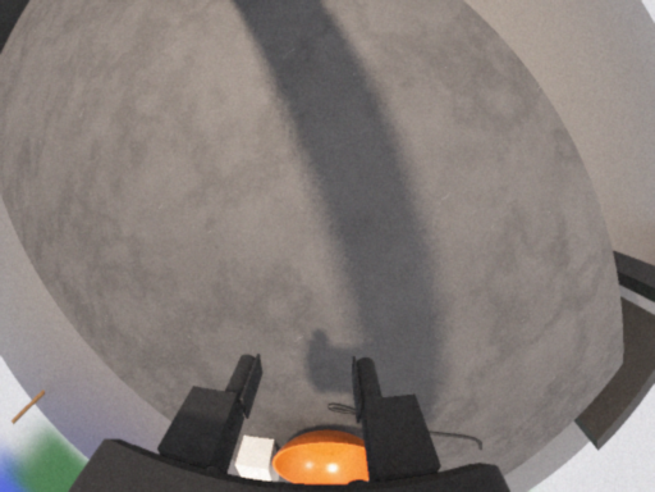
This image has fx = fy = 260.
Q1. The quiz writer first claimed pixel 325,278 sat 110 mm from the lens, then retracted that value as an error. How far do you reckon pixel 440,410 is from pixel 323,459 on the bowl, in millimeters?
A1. ~179 mm

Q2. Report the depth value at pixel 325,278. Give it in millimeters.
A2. ~225 mm

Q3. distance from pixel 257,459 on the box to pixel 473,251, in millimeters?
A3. ~352 mm

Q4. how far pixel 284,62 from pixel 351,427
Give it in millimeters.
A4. ~402 mm

